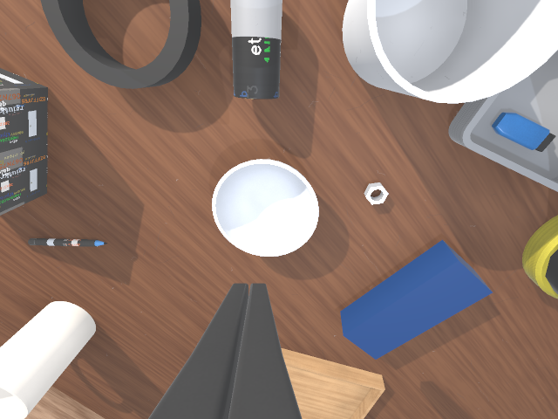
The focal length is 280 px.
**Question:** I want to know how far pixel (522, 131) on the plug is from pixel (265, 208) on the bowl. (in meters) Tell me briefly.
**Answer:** Roughly 0.203 m.

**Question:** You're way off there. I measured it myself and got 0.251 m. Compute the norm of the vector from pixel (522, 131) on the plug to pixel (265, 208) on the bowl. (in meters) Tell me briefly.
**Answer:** I get 0.251 m.

